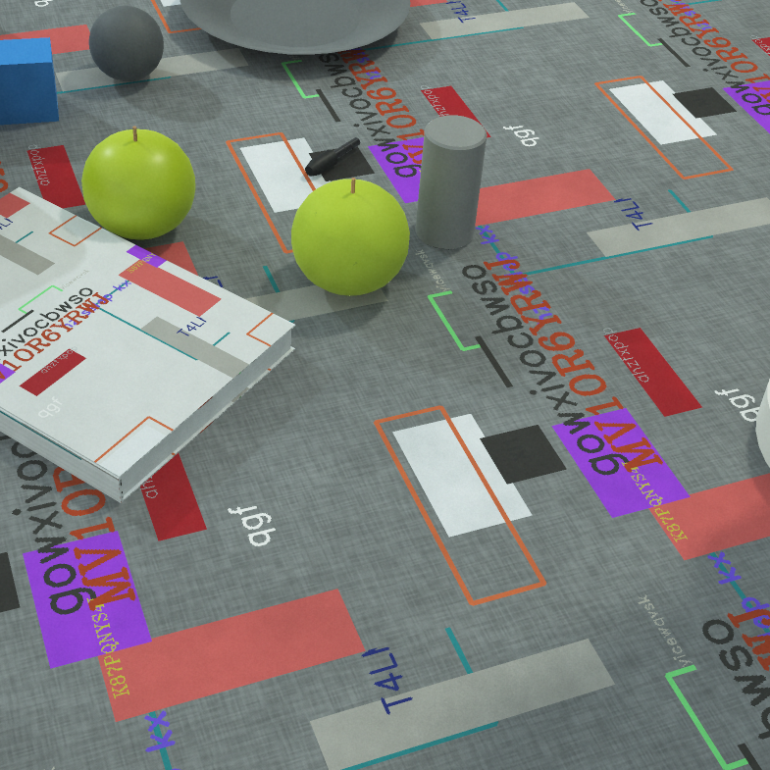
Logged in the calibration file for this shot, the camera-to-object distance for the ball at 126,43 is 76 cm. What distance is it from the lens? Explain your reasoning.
Distance ≈ 76.0 cm (your figure)
There's nothing to calculate: the depth is 76.0 cm.
